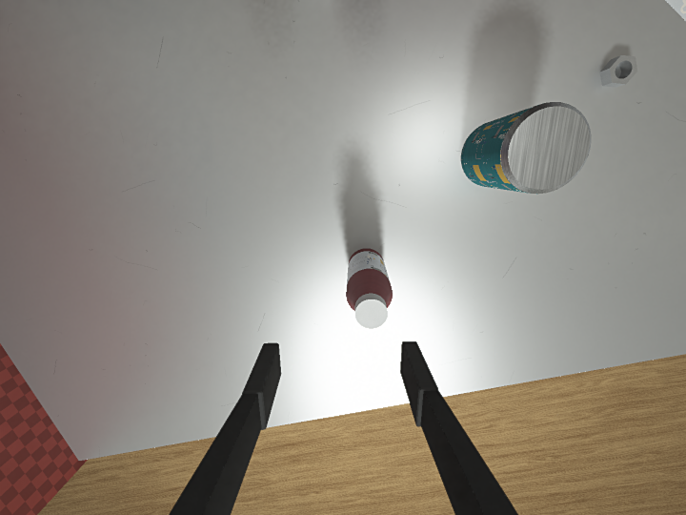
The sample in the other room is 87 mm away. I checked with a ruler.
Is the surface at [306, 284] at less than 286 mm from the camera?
no
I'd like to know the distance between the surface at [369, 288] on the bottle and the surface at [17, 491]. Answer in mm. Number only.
629
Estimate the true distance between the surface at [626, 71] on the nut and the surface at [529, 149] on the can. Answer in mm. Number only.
196
